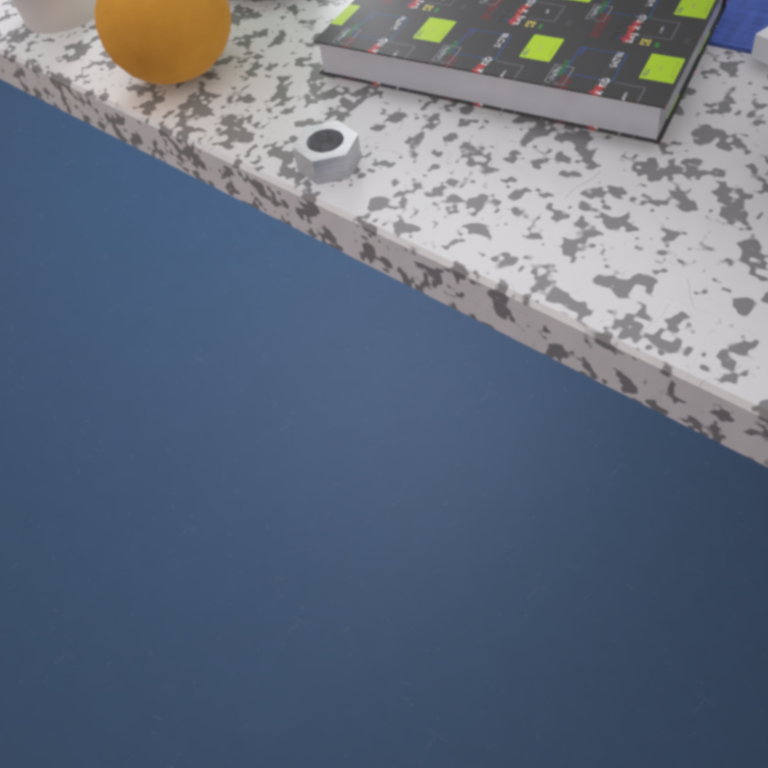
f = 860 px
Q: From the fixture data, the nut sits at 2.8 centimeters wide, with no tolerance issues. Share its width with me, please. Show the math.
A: Real size = 2.8 cm (your figure)
Answer: 2.8 cm
